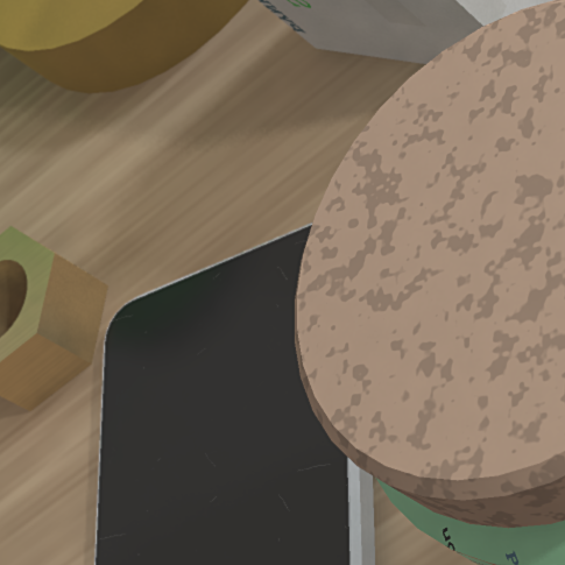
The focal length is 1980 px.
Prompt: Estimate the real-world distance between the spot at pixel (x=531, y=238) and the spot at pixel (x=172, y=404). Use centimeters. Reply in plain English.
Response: It's about 21.9 centimeters.

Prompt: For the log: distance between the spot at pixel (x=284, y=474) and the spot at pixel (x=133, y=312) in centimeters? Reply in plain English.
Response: Somewhere around 7.5 centimeters.

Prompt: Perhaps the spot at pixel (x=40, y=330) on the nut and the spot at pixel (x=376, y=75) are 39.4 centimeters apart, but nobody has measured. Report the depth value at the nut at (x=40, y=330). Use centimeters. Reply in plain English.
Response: Around 49.4 centimeters.

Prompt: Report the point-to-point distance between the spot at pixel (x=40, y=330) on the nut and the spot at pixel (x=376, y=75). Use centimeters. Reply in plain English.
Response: About 10.5 centimeters.

